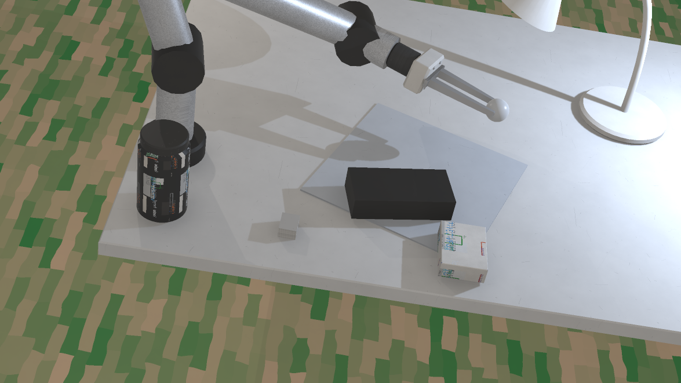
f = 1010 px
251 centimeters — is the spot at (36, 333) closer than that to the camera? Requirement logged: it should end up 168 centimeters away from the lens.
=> Yes
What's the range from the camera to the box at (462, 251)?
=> ~146 centimeters
